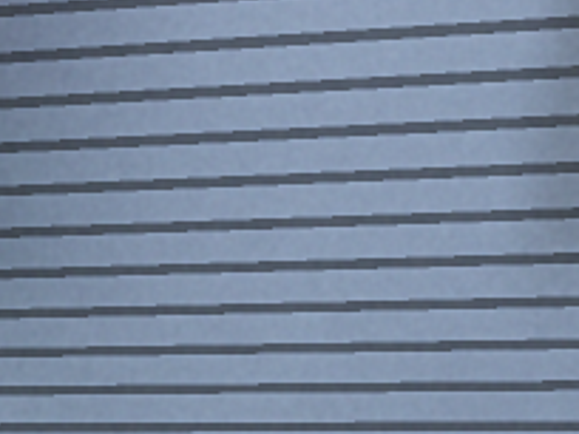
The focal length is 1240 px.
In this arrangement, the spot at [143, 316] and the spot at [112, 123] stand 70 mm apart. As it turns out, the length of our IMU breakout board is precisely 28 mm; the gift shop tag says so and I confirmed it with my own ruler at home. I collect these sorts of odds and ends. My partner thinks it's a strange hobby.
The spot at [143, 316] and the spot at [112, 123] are 70 mm apart.
